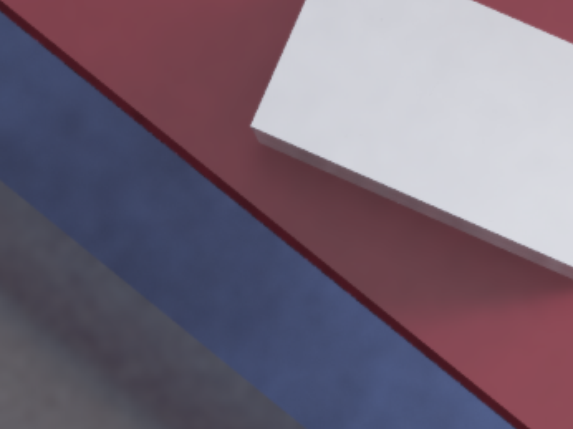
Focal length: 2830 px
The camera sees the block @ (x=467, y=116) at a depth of 25.1 in.
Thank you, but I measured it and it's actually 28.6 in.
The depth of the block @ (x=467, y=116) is 28.6 in.
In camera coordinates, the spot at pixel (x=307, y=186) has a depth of 30.9 in.
